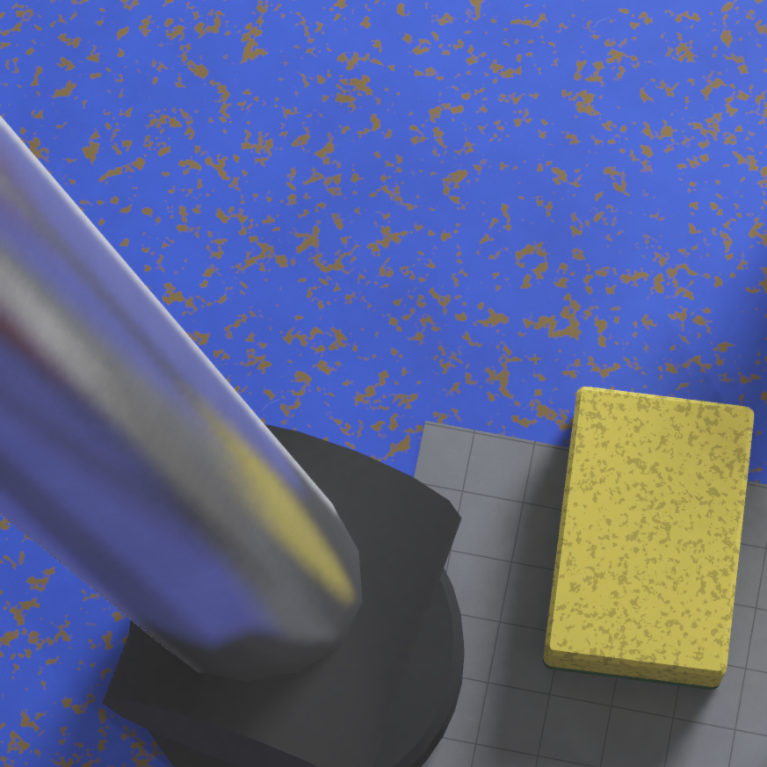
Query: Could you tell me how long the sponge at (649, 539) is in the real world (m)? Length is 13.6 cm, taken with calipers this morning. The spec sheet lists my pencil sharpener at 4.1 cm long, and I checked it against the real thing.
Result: 0.136 meters
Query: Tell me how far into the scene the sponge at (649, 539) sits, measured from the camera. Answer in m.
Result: 1.352 meters
